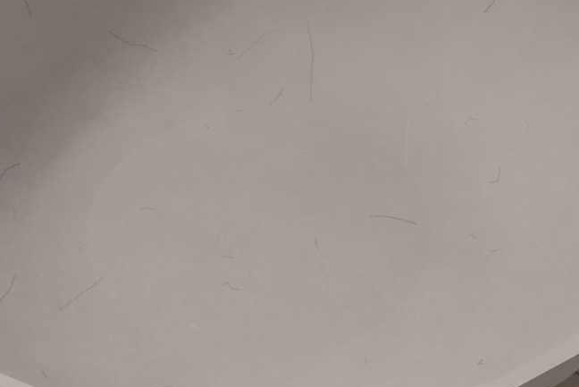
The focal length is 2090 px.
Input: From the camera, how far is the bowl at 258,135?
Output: 418 mm
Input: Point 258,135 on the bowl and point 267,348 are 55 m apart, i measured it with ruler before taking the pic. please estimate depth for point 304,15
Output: 433 mm
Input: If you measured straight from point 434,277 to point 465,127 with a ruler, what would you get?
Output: 39 mm
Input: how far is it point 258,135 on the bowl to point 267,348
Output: About 55 mm, going by the photo. Is 55 m a typo?
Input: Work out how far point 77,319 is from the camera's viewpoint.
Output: 384 mm
